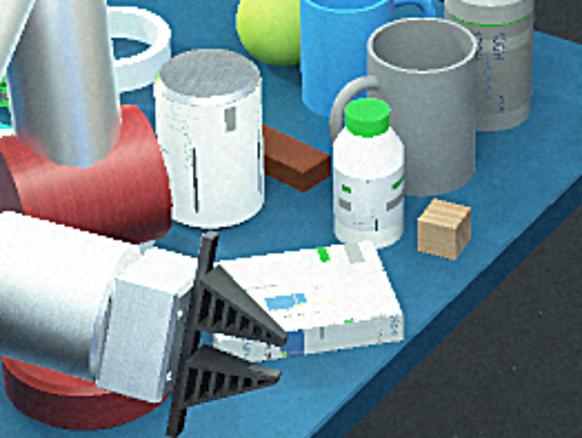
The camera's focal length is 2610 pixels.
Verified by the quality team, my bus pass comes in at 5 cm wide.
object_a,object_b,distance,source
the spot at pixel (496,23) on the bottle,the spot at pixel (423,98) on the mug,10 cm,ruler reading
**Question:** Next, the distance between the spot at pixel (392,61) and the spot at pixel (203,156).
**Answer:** 17 cm

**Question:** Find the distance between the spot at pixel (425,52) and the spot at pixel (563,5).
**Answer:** 198 cm

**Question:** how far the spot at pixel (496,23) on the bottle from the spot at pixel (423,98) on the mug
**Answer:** 10 cm

